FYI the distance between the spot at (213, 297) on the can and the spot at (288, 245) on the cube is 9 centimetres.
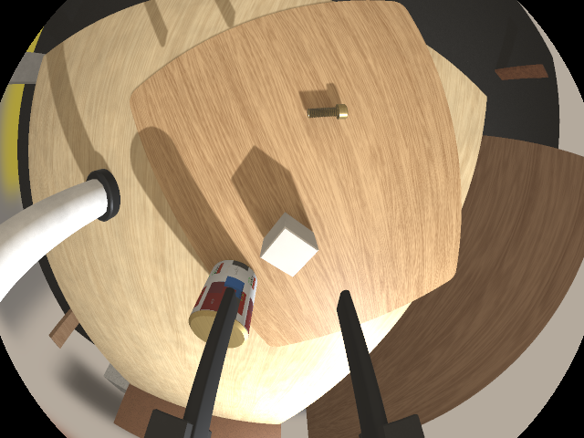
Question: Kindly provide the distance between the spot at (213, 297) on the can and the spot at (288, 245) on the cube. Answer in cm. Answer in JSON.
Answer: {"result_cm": 9}

